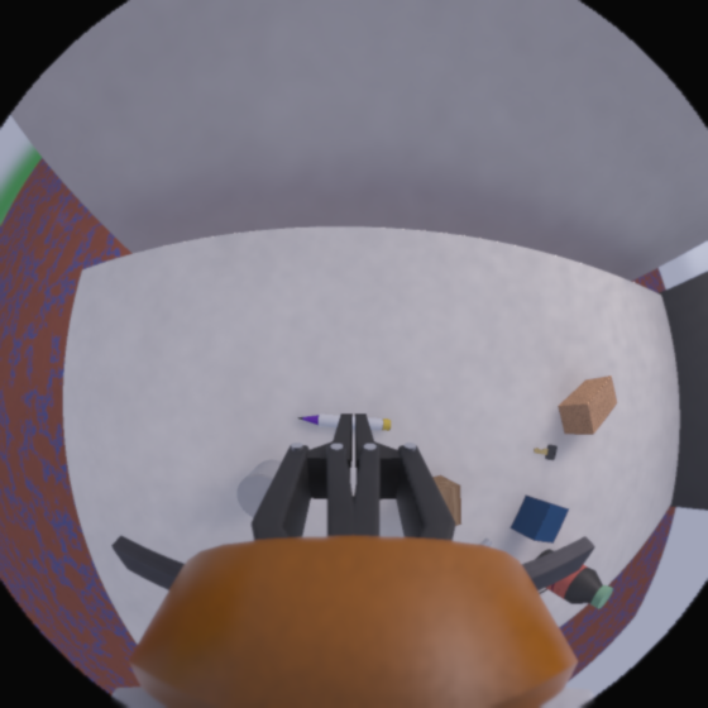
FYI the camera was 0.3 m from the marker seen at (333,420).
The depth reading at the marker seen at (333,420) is 0.3 m.
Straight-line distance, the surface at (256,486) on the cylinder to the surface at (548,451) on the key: 0.45 m.
